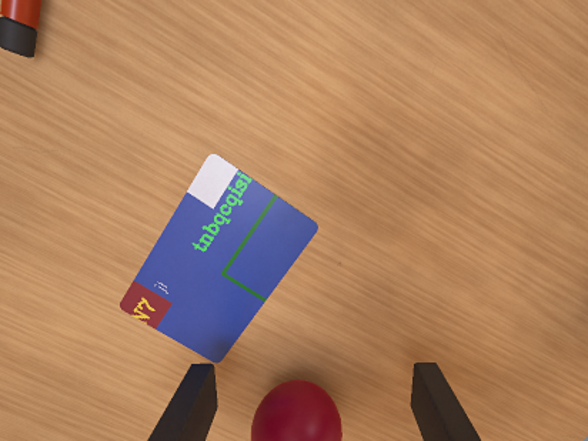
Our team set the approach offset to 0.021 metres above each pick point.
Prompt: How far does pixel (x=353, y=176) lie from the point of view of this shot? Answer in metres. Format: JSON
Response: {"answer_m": 0.124}

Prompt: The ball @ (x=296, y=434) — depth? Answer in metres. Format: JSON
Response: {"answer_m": 0.116}

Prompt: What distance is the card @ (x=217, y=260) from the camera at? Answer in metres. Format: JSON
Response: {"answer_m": 0.138}

